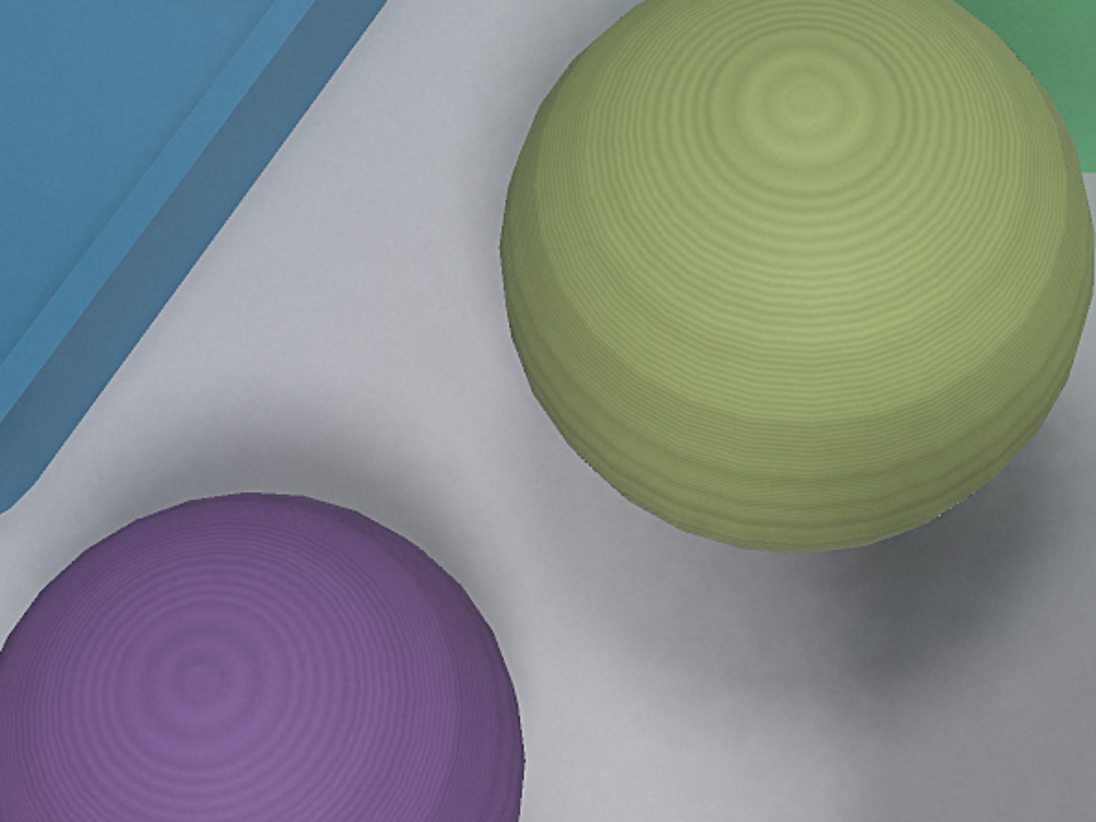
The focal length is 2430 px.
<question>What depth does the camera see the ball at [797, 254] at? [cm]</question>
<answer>That's 24.1 centimetres.</answer>
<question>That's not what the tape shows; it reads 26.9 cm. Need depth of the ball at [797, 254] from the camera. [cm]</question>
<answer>26.9 centimetres, as you mentioned.</answer>
